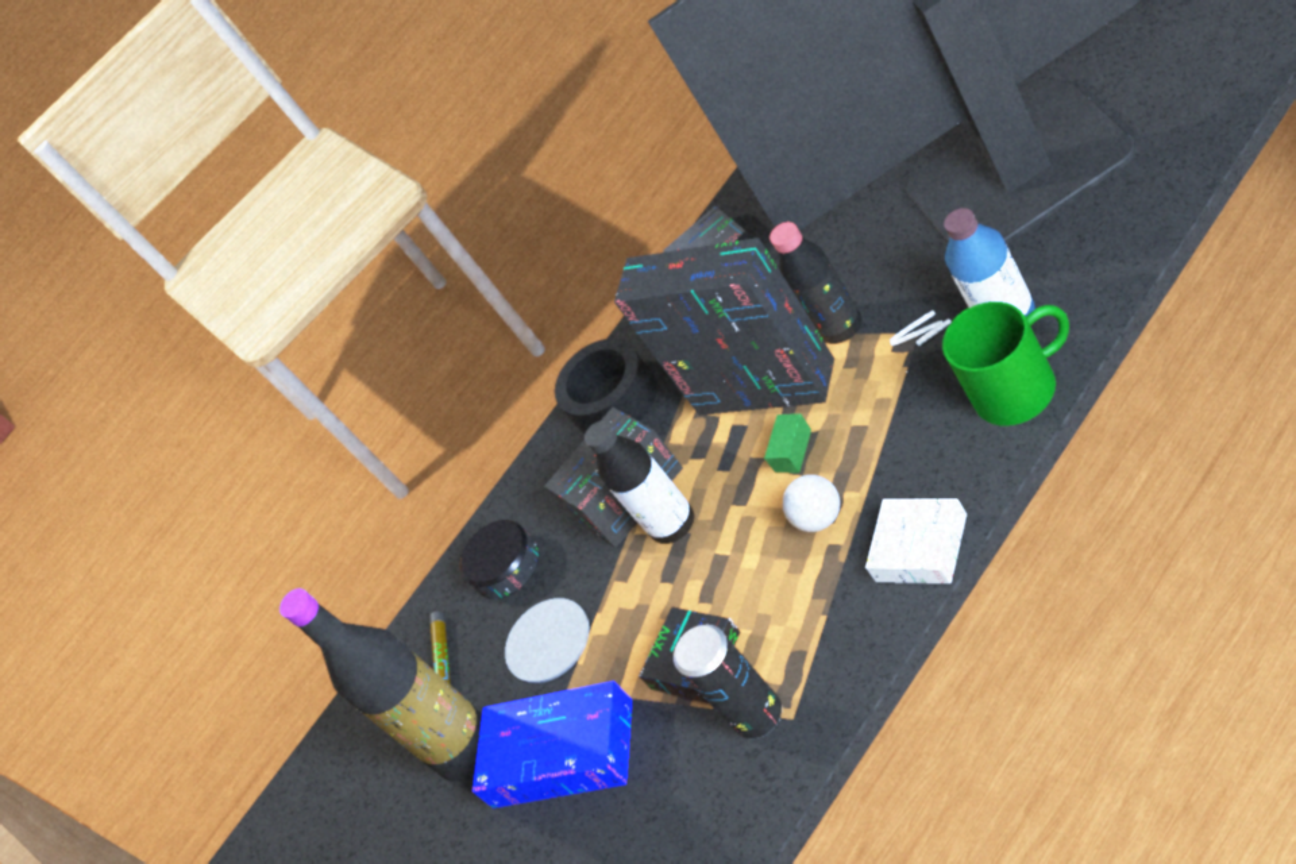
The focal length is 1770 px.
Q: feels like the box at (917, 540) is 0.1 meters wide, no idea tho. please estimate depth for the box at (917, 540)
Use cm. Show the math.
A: Actual size ~ 8.2 cm
Edges: (873, 539), (958, 542)
Size in the image = sqrt((958 - 873)**2 + (542 - 539)**2) = 85 px
Distance = focal length * actual size / size in the image = 1770 * 8.2 / 85 = 170.8 cm
